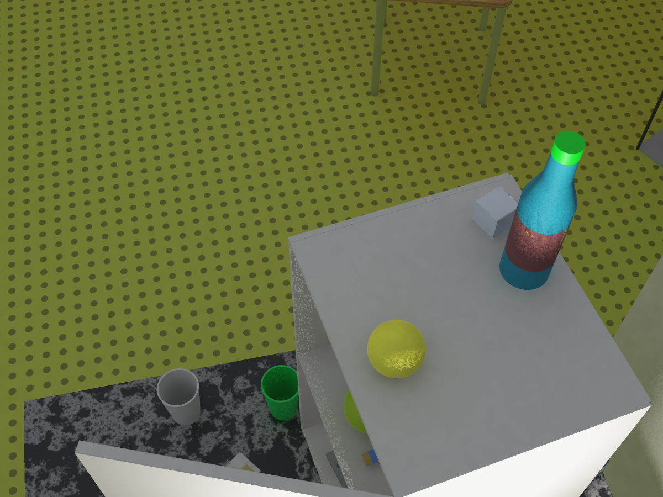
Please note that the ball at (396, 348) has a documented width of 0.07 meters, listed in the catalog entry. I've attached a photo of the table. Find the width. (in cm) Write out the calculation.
Actual size = 7.0 cm (given)
Answer: 7.0 cm
